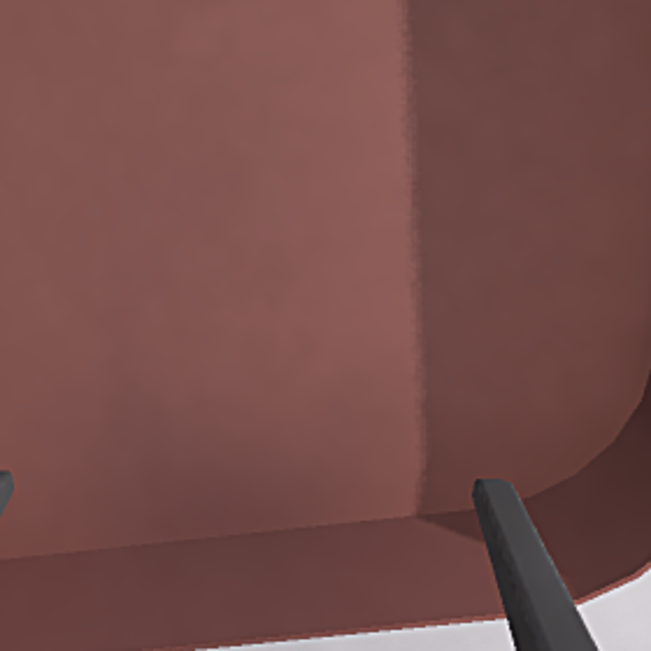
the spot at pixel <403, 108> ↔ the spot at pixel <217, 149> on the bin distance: 2.2 in
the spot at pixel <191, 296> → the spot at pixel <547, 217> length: 4.6 in
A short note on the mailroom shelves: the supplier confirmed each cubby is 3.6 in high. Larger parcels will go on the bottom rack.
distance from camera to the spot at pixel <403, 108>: 9.1 in
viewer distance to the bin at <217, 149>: 9.2 in
